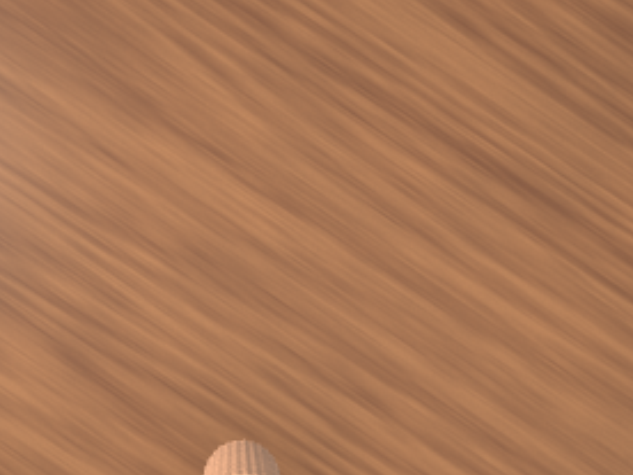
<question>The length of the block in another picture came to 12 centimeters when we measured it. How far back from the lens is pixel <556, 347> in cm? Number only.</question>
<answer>13.6</answer>
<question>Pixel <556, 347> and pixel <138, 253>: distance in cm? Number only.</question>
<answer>10.3</answer>
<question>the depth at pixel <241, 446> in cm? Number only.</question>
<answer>11.5</answer>
